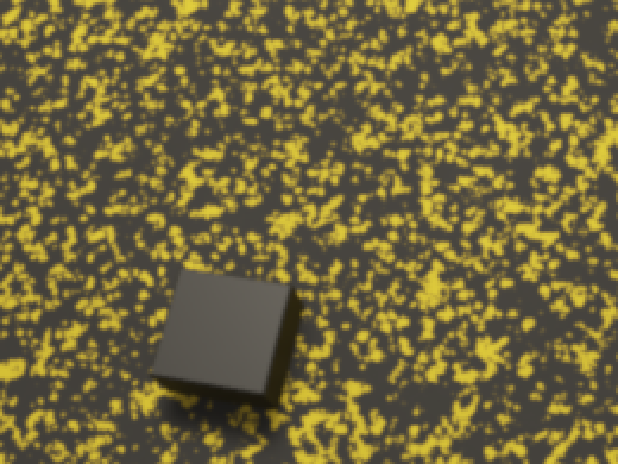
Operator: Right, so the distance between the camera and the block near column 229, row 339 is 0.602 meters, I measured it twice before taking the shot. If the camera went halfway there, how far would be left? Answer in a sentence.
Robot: That would be 0.301 meters.
